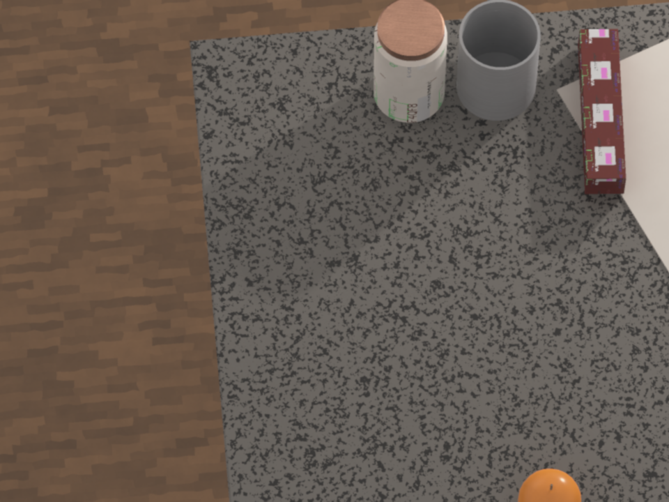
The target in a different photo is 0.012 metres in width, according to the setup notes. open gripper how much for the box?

0.04 metres.

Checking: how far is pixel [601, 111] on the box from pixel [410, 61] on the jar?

0.23 metres.

